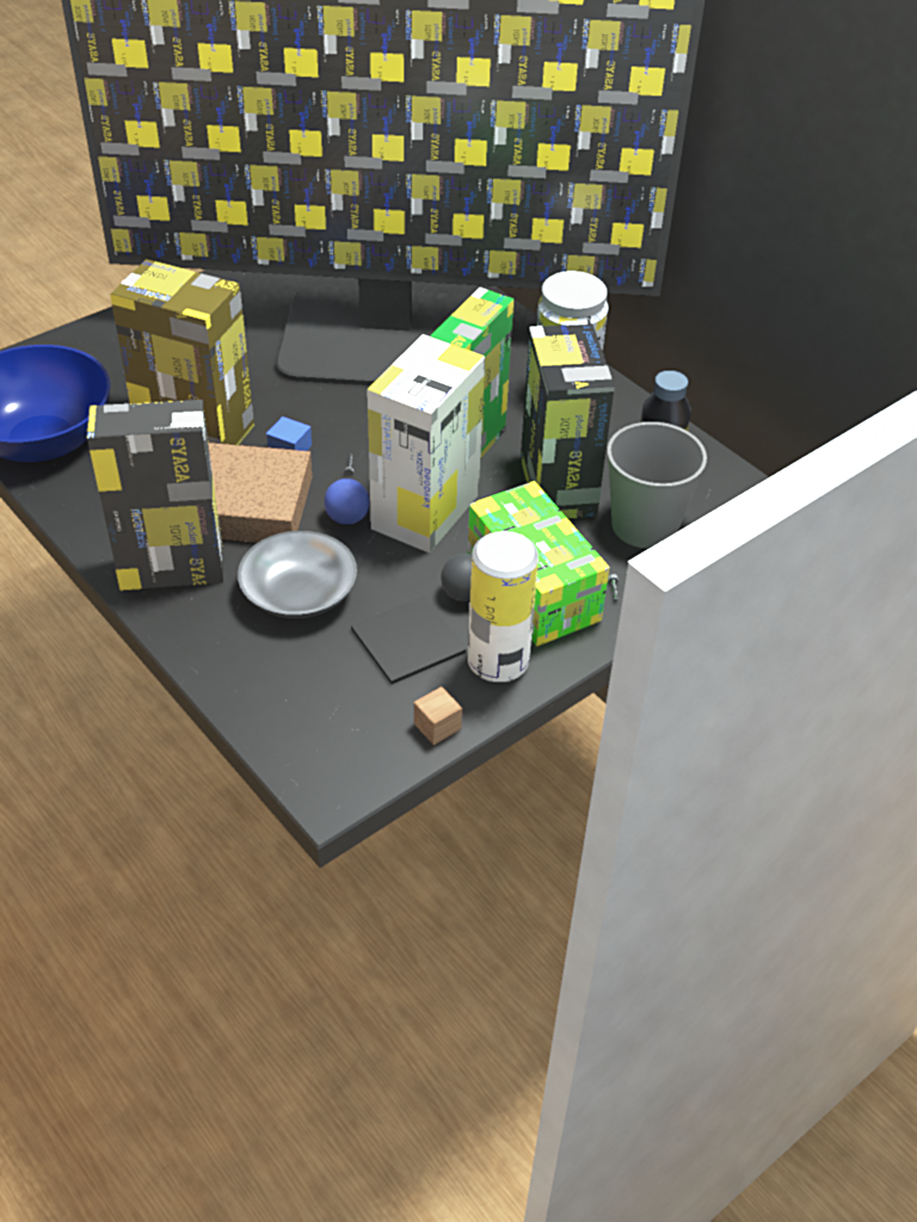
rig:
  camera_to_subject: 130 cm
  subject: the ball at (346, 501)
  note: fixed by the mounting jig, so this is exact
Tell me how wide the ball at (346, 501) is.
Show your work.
Depth = 130.0 cm (your figure)
Edges: (325, 501), (368, 501)
Apparent span = 368 − 325 = 43 px
Focal length ≈ 1380 px
Physical span = depth × apparent span / focal length = 130.0 × 43 / 1380 = 4.1 cm
